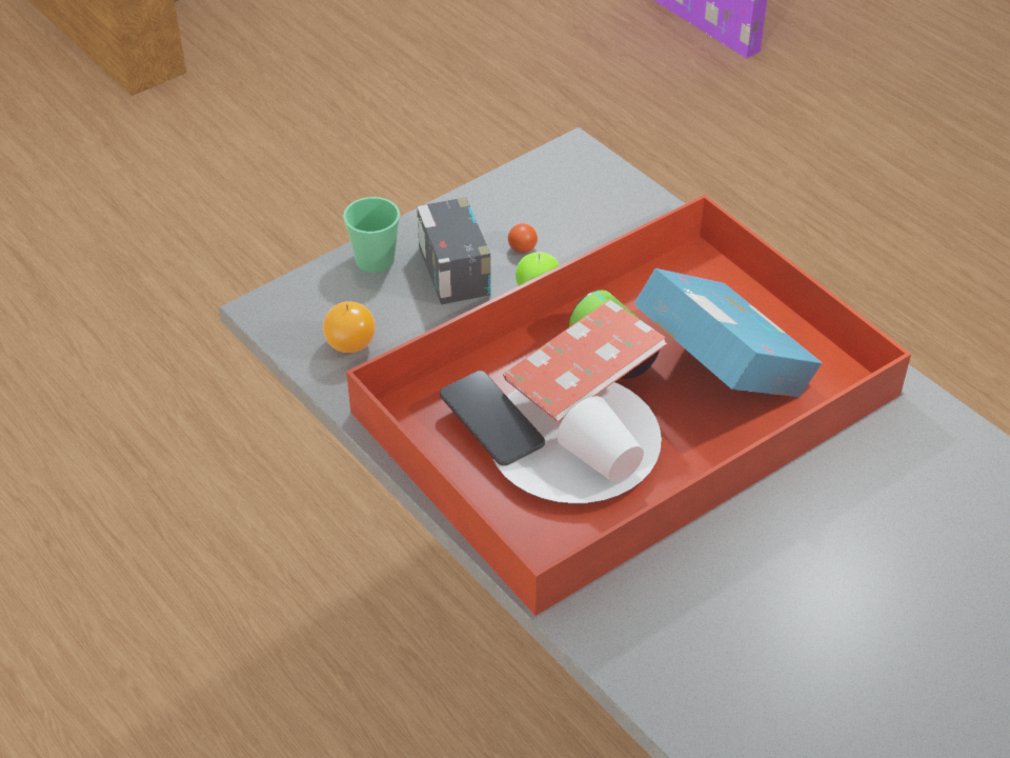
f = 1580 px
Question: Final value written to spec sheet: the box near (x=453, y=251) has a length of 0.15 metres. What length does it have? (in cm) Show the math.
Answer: True span ~ 15.0 cm (given)
Answer: 15.0 cm
